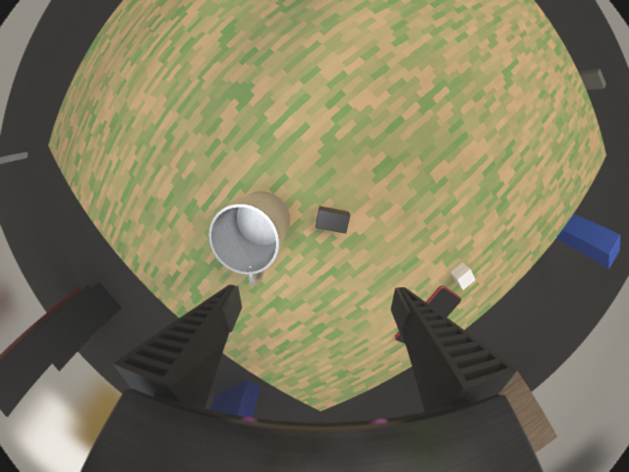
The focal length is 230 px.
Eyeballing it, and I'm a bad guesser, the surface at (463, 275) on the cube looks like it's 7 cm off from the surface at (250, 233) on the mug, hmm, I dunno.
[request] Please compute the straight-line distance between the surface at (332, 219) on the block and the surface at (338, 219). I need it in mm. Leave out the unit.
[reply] 8
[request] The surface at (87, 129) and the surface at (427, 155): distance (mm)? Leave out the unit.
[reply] 668
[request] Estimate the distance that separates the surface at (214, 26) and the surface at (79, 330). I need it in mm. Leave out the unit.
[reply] 2131
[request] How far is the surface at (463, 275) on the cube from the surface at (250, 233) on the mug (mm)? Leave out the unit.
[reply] 363
